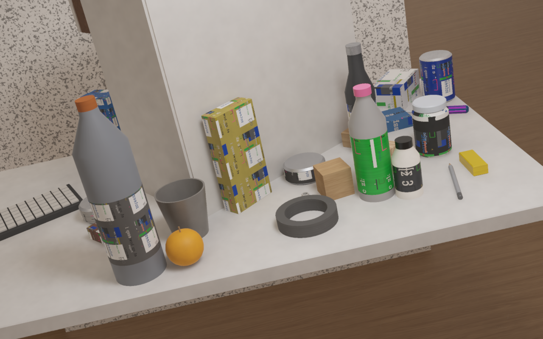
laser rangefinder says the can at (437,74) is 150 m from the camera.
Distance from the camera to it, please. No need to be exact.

It looks closer to 149 cm, so I'd double-check that 150 m.

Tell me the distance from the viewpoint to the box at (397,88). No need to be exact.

It's about 150 cm away.

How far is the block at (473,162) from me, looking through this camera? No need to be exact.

Close to 118 cm.

